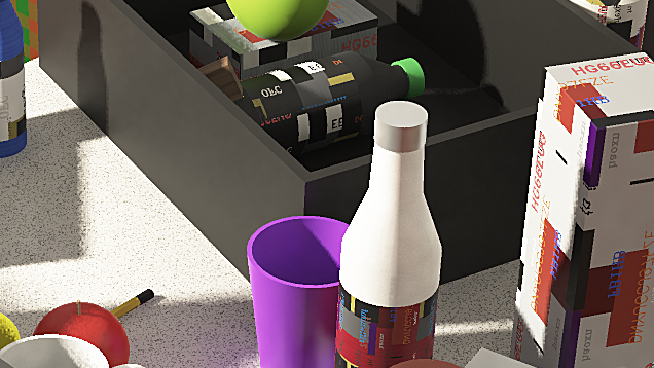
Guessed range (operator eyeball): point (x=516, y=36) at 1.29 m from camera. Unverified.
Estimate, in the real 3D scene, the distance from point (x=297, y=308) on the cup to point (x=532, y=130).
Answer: The distance is about 0.24 m.
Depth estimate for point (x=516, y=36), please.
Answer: Its depth is about 1.68 m.
